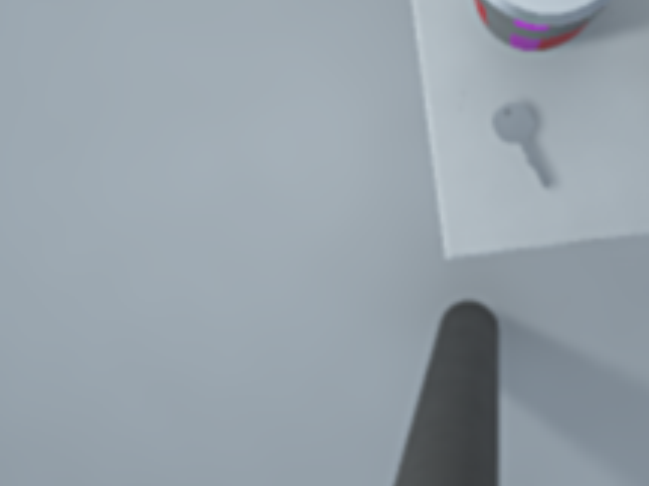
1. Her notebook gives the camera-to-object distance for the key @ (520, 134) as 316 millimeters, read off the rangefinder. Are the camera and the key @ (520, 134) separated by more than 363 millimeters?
no
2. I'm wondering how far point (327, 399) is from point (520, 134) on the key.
693 millimeters
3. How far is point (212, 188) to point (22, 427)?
399 millimeters
